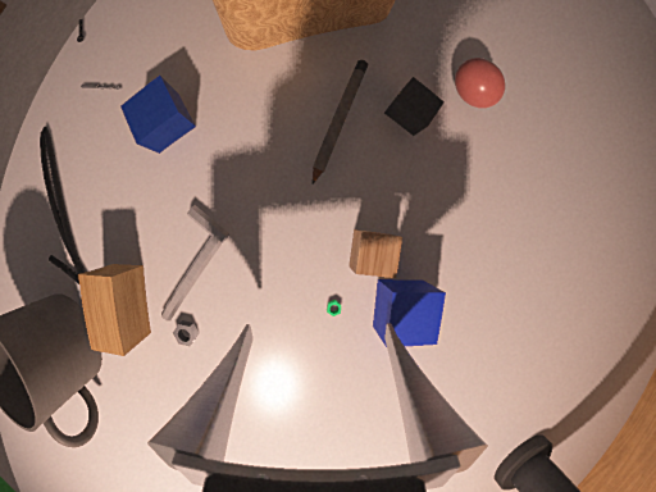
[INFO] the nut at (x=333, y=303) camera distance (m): 0.194
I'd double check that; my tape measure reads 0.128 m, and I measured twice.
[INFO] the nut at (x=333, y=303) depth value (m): 0.128
